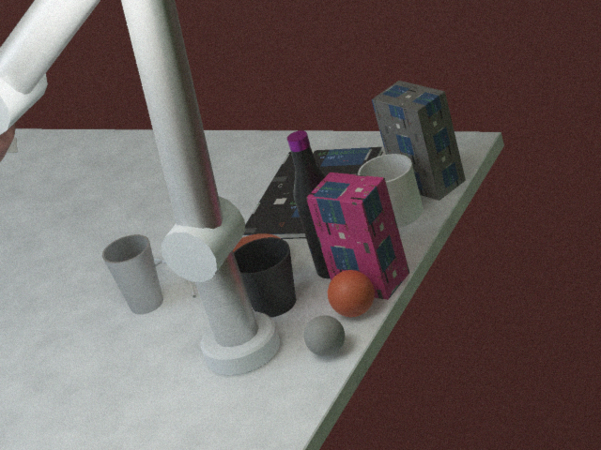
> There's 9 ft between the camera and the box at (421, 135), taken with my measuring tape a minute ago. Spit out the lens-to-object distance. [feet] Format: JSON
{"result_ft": 9}
